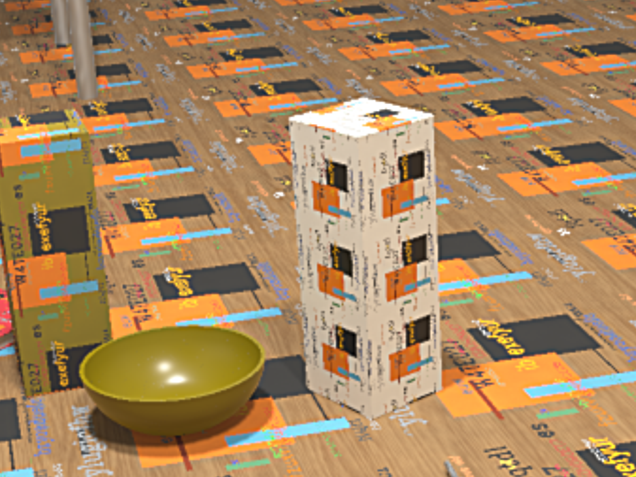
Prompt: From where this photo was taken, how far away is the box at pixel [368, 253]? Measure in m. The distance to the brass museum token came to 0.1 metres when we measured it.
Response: Approx. 1.06 metres

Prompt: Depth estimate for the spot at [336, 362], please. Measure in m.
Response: Approx. 1.11 metres

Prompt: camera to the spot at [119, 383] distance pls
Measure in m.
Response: Approx. 1.14 metres

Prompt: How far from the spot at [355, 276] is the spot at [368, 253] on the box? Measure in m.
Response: Approx. 0.02 metres

